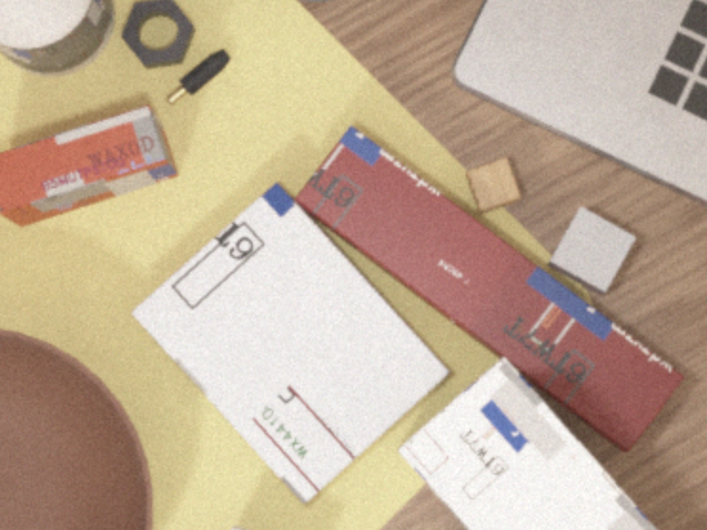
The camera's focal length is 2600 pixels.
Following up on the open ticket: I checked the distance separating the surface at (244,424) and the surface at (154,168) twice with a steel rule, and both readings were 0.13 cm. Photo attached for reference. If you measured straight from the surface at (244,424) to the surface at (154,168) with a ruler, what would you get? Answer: 0.13 cm can't be right. It looks like about 0.13 meters.
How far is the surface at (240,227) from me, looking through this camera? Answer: Roughly 1.29 meters from the viewpoint.
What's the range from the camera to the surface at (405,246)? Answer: About 1.28 meters from the camera.
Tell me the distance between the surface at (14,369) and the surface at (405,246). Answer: Estimated: 0.2 meters.
